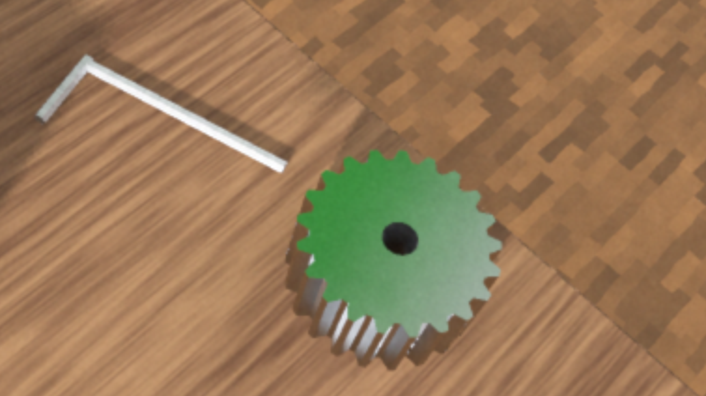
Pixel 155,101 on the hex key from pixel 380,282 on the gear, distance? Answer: It's about 8.4 cm.
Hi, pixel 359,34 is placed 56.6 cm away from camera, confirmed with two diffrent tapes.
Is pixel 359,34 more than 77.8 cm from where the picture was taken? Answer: No
